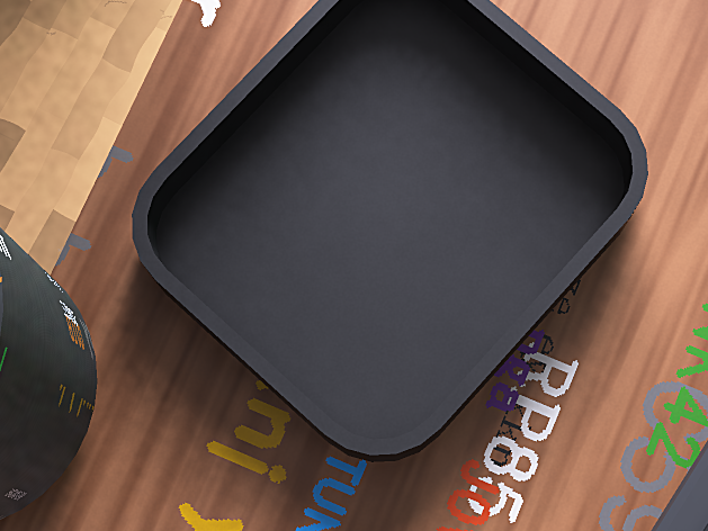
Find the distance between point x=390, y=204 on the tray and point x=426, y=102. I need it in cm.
roughly 3 cm

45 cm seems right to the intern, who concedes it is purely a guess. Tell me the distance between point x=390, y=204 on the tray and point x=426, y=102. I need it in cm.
roughly 3 cm

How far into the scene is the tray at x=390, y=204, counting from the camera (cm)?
roughly 43.2 cm

